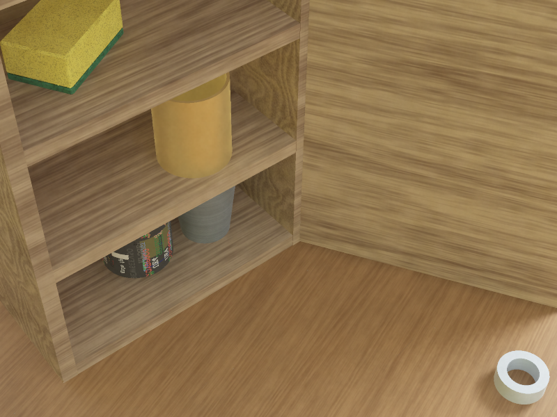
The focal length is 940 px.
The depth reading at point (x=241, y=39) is 32.6 inches.
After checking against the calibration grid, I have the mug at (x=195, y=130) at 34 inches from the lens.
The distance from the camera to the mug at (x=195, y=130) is 34 inches.
